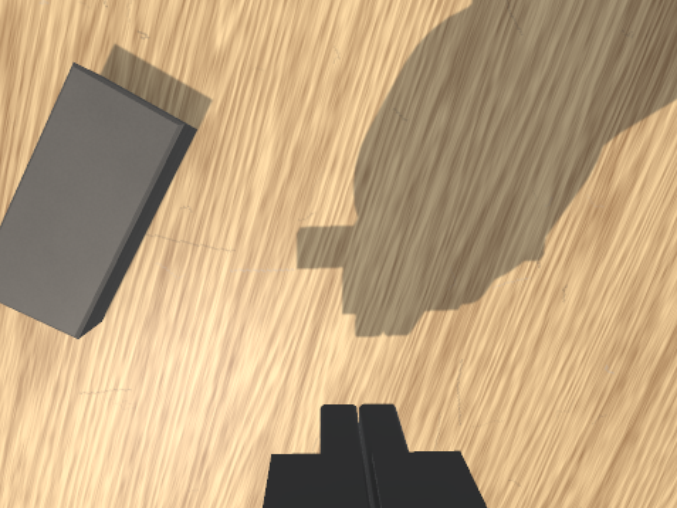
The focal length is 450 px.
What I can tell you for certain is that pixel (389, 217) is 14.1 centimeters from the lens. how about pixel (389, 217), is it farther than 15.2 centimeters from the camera nope
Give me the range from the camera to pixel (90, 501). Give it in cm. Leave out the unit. 15.1
